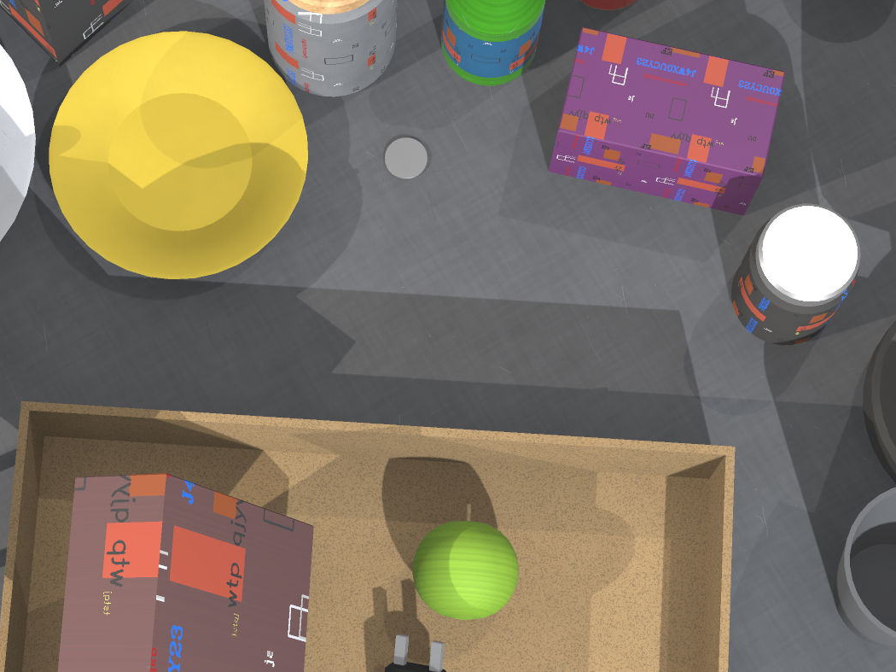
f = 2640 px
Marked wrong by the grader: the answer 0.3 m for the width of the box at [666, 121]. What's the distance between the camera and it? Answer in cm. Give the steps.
True size ≈ 11.9 cm
Opposite edges: (565, 98), (769, 144)
Size in pixels = √((769 - 565)² + (144 - 98)²) = 209 px
Distance = focal length × true size / size in pixels = 2640 × 11.9 / 209 = 150.3 cm
